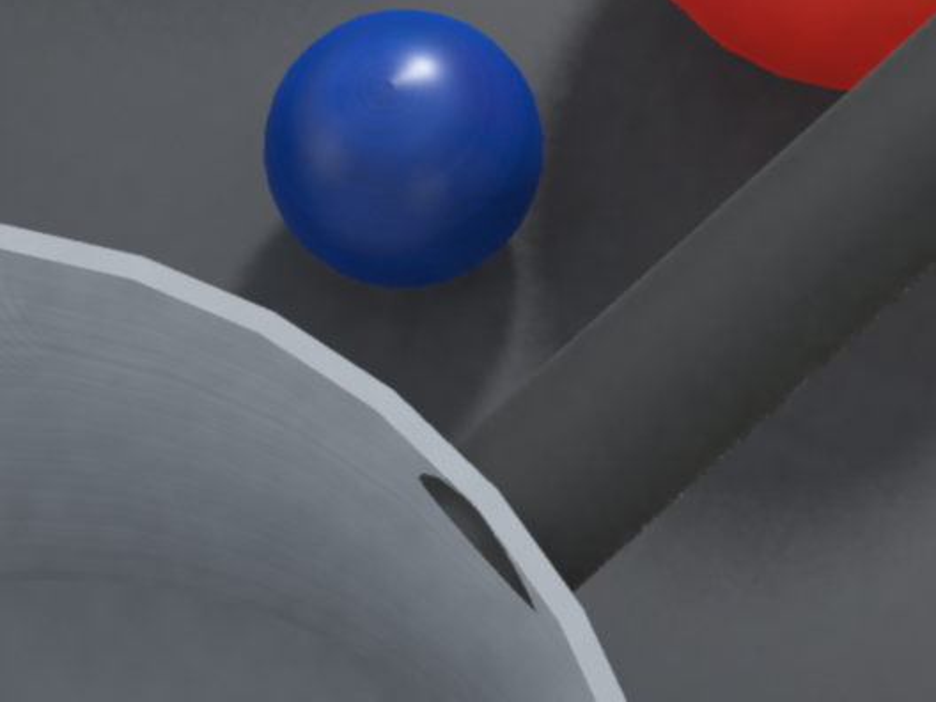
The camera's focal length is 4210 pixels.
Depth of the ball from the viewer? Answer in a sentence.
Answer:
Its depth is about 22.9 in.
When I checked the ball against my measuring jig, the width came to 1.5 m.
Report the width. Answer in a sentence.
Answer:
1.5 m can't be right. It looks like about 1.5 in.
